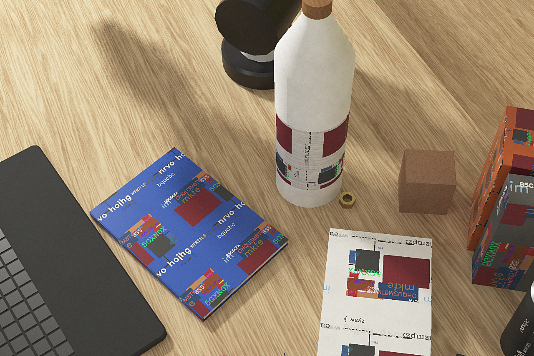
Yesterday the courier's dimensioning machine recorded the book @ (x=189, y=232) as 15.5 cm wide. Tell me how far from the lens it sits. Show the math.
Actual size ≈ 15.5 cm (as stated)
Edge pixels: (148, 270), (225, 188)
Size in the image = √((225 − 148)² + (270 − 188)²) = 112 px
Focal length ≈ 720 px
Depth = focal length × actual size ÷ size in the image = 720 × 15.5 ÷ 112 = 99.6 cm
